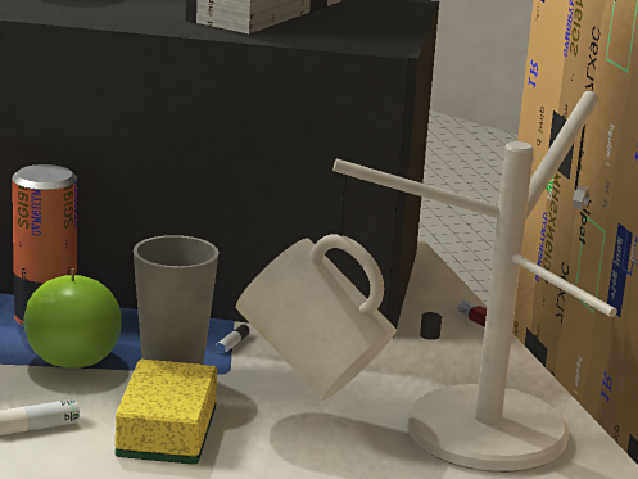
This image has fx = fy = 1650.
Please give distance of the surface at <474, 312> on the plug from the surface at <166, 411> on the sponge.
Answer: 368 millimeters
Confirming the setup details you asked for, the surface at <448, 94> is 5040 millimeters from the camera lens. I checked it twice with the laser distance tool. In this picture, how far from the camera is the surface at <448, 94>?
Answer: 5040 millimeters
